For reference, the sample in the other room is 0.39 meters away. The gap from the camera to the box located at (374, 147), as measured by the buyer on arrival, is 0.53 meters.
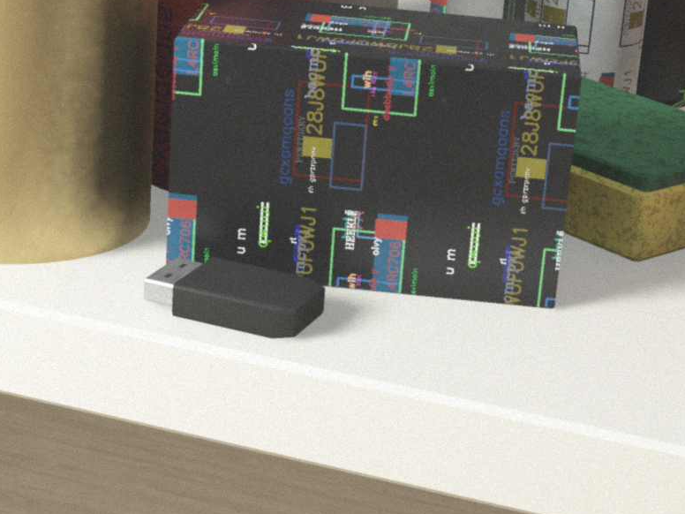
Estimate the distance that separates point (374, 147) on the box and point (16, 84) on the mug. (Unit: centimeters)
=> 10.2 cm
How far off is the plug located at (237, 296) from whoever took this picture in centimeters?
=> 51 cm
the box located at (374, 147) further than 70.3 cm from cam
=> No
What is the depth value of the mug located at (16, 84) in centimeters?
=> 52.7 cm
